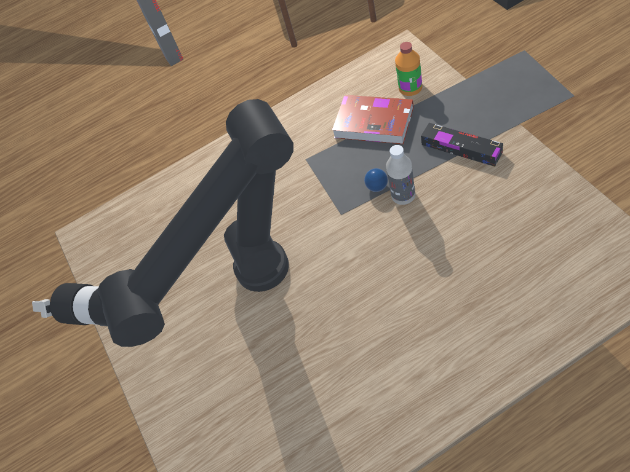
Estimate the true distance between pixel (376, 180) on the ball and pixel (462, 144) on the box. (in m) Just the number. 0.23
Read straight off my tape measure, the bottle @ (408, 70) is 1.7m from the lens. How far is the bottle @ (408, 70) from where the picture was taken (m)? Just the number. 1.7
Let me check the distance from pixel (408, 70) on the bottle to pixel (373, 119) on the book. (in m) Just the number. 0.15
